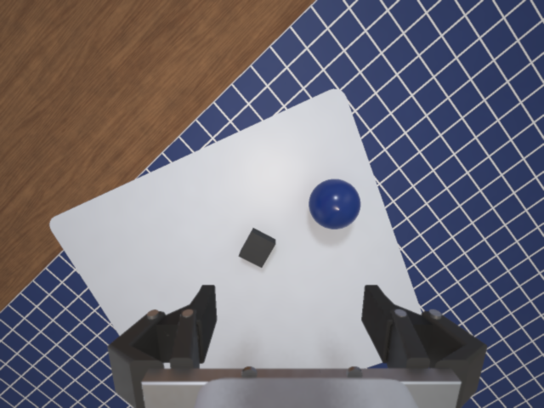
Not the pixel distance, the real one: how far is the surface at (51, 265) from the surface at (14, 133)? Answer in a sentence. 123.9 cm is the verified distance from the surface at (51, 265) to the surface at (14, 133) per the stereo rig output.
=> I get 123.9 cm.
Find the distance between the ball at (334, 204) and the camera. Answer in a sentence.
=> It's 34.2 cm away.
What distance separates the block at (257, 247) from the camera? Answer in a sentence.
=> The camera is 41.3 cm from the block at (257, 247).
